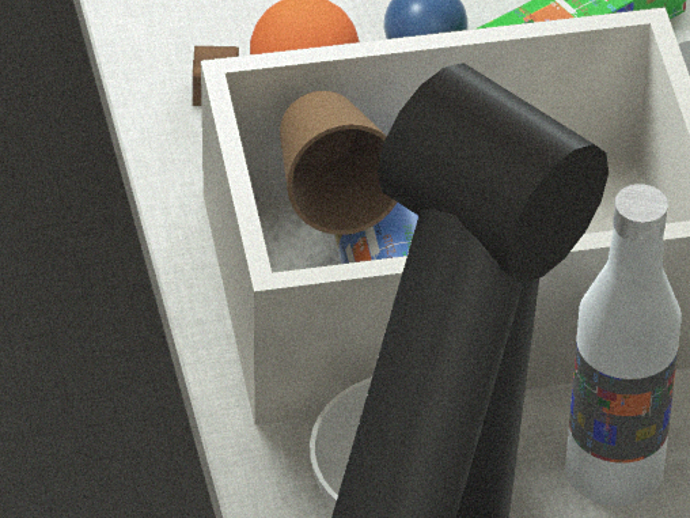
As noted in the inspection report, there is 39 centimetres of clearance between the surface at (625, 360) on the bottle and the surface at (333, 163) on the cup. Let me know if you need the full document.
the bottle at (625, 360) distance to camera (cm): 300
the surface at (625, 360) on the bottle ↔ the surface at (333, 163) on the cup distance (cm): 39
